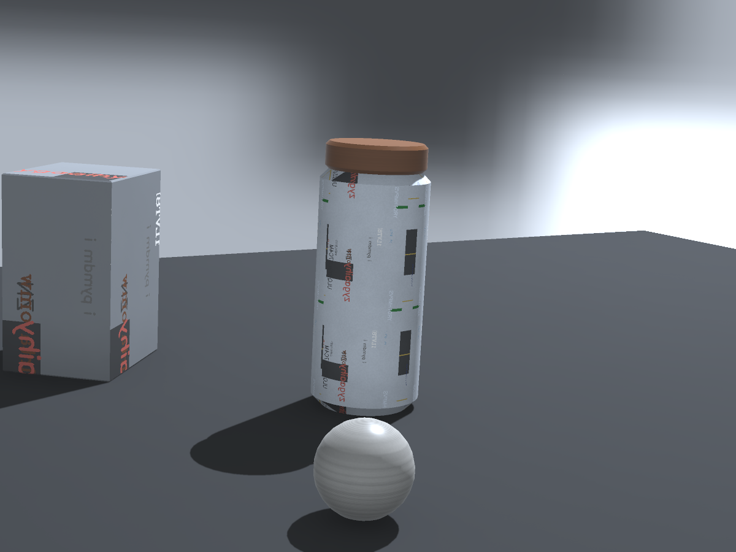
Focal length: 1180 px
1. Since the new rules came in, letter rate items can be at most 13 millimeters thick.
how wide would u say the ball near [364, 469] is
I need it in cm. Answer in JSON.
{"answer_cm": 4.2}
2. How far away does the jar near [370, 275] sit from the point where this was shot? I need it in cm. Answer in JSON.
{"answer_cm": 61.8}
